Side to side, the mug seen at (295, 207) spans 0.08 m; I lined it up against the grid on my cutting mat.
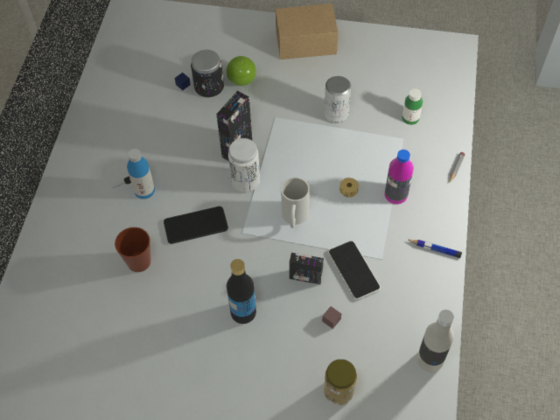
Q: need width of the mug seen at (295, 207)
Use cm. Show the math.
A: Physical span: about 8.0 cm (given)
There's nothing to calculate: the width is 8.0 cm.
